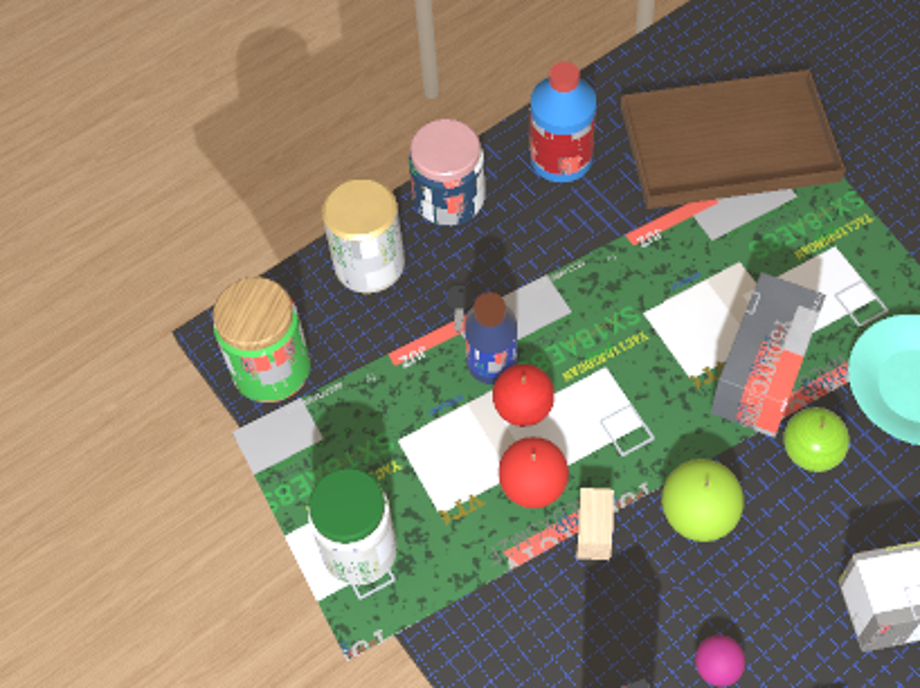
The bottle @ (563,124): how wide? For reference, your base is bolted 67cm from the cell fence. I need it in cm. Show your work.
Distance ≈ 144.4 cm
Opposite edges: (531, 121), (594, 121)
Apparent size = 594 - 531 = 63 px
Focal length ≈ 1400 px
Actual size = distance · apparent size / focal length = 144.4 · 63 / 1400 = 6.5 cm
